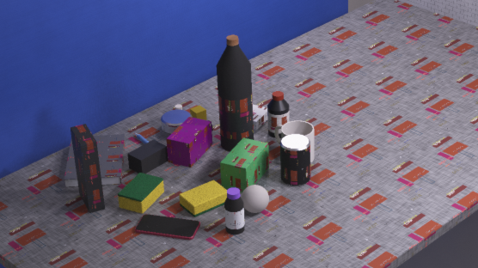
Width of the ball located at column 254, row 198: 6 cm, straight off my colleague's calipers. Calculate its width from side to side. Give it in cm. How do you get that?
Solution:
True size ~ 6.0 cm, as given
No estimate is needed, so the answer is 6.0 cm.
